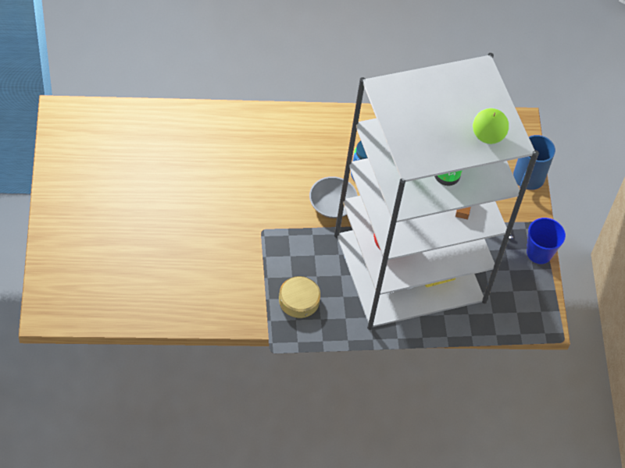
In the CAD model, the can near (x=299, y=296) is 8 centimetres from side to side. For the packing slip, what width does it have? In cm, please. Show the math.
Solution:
Real size ≈ 8.0 cm (as stated)
So the width is 8.0 cm.
